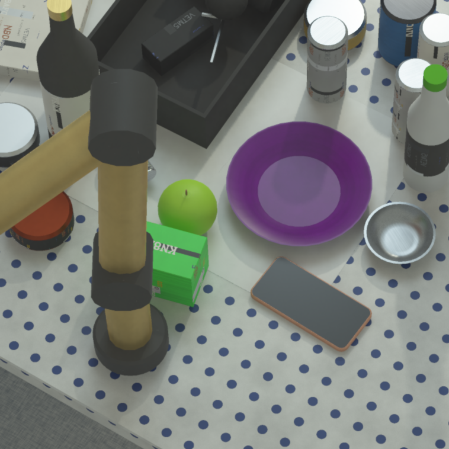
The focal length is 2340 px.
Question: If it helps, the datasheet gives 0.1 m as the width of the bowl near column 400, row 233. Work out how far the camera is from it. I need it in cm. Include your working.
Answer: Actual span = 10.0 cm (from the question)
Opposite edges: (364, 233), (435, 233)
Span in the image = 435 - 364 = 71 px
Distance from the camera = focal length * actual span / span in the image = 2340 * 10.0 / 71 = 329.6 cm
